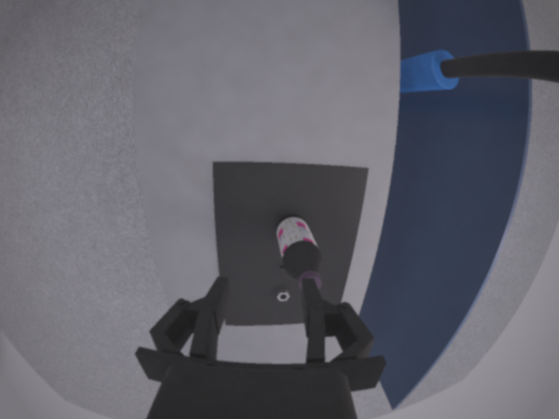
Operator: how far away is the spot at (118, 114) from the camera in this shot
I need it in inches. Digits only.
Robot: 38.2
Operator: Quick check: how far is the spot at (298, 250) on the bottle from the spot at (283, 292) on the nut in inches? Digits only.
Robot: 8.4
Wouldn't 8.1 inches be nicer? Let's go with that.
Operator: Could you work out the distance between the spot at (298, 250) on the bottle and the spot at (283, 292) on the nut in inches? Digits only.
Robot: 8.4
